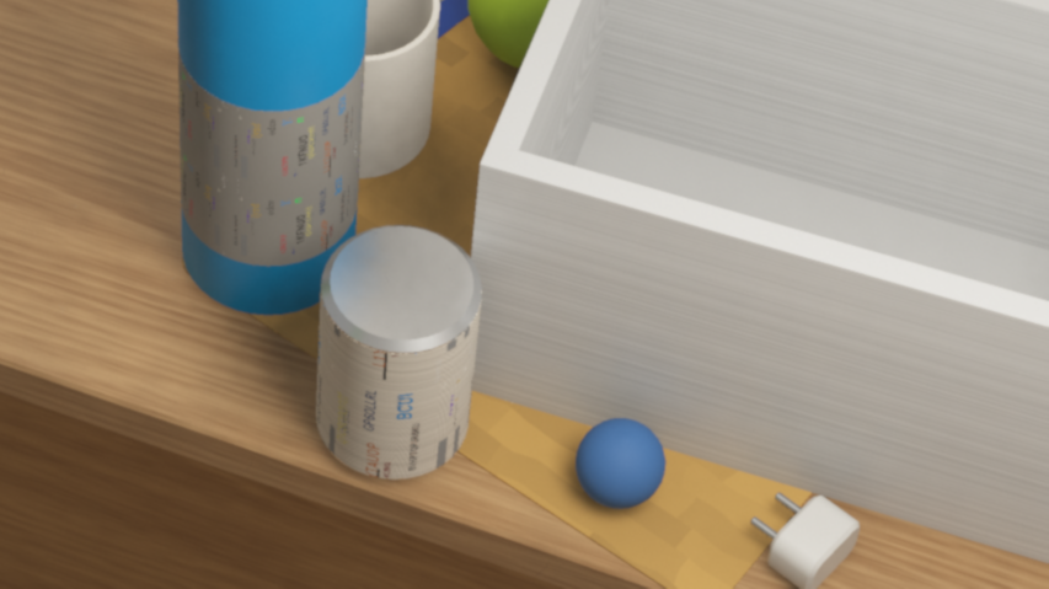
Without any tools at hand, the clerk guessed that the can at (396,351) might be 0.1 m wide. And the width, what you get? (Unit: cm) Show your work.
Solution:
Depth ≈ 140.4 cm
Endpoints: (318, 347), (475, 357)
Span in pixels = √((475 - 318)² + (357 - 347)²) = 157 px
Focal length ≈ 3030 px
Physical span = depth · span in pixels / focal length = 140.4 · 157 / 3030 = 7.3 cm
